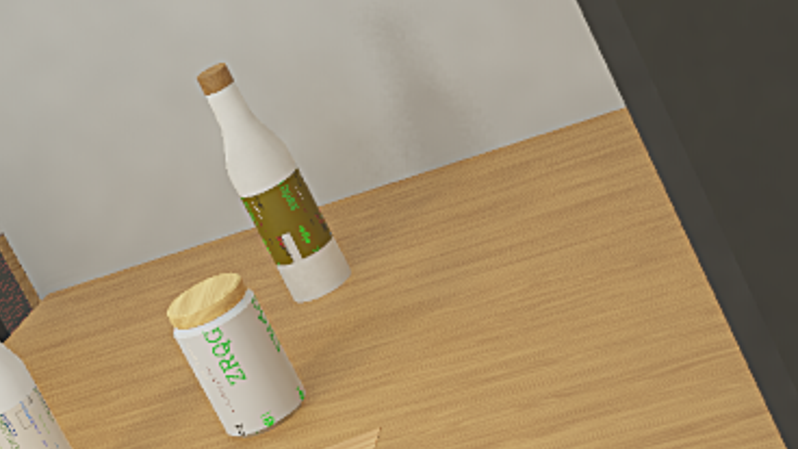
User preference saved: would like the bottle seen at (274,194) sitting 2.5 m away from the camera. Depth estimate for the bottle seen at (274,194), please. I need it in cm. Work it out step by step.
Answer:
Physical size ≈ 6.0 cm
Endpoints: (239, 195), (297, 165)
Apparent size = √((297 − 239)² + (195 − 165)²) = 65 px
Focal length ≈ 2870 px
Distance from the camera = focal length × physical size ÷ apparent size = 2870 × 6.0 ÷ 65 = 264.9 cm
